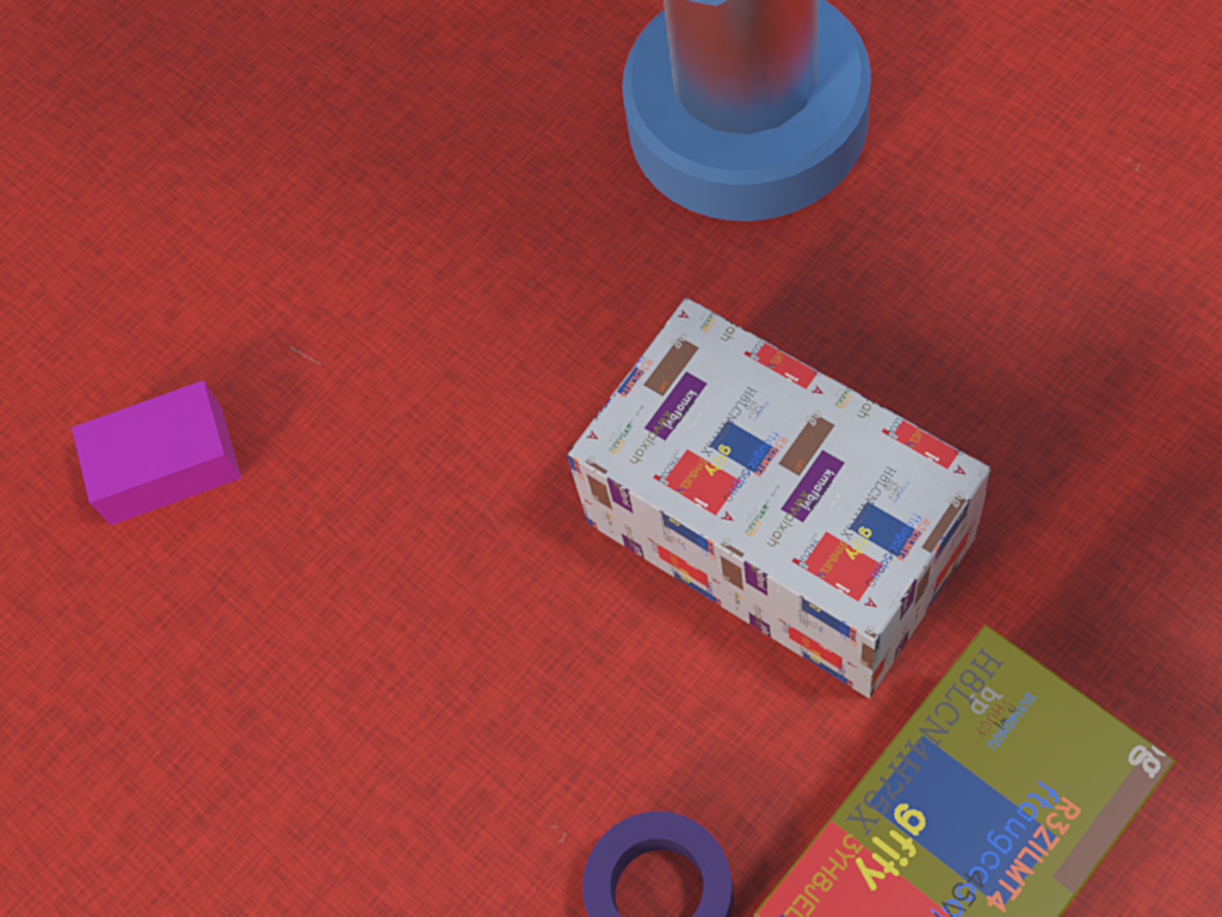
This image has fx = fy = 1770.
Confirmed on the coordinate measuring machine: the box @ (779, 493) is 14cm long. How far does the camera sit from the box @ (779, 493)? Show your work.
Actual size ≈ 14.0 cm (given)
Endpoints: (617, 388), (940, 589)
Size in the image = √((940 − 617)² + (589 − 388)²) = 380 px
Depth = focal length × actual size / size in the image = 1770 × 14.0 / 380 = 65.2 cm
